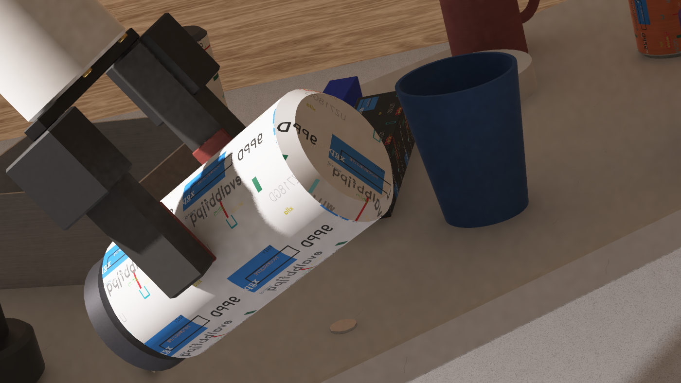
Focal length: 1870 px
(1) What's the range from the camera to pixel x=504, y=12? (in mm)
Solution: The distance between the lens and pixel x=504, y=12 is 1656 millimeters.
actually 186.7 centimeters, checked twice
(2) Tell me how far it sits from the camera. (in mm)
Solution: The distance from the camera to pixel x=504, y=12 is 1867 millimeters.
